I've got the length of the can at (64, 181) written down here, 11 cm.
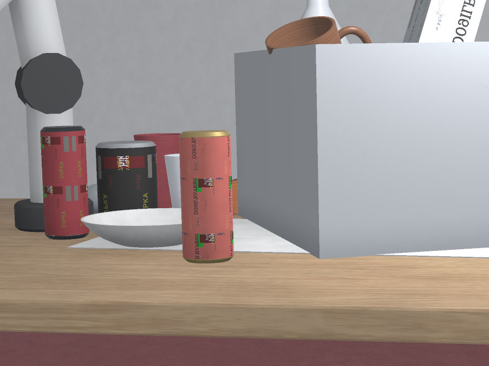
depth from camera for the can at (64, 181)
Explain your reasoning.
True size ≈ 11.0 cm (given)
Edge pixels: (62, 126), (67, 239)
Size in pixels = √((67 − 62)² + (239 − 126)²) = 113 px
Focal length ≈ 1150 px
Distance from the camera = focal length × true size ÷ size in pixels = 1150 × 11.0 ÷ 113 = 111.9 cm
